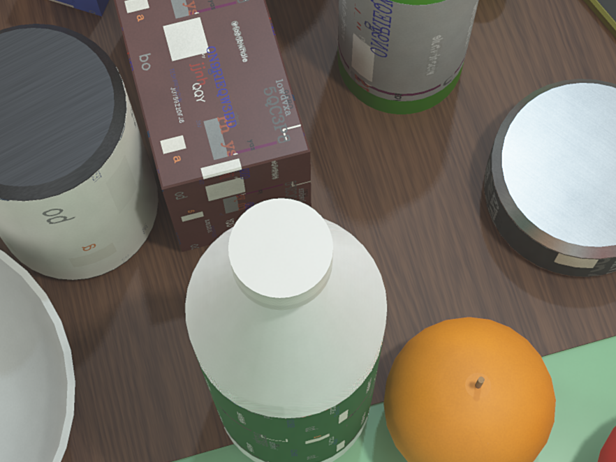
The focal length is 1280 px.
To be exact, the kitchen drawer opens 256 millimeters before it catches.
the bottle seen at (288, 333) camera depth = 388 millimeters
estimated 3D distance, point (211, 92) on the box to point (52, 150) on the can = 74 millimeters
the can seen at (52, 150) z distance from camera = 478 millimeters
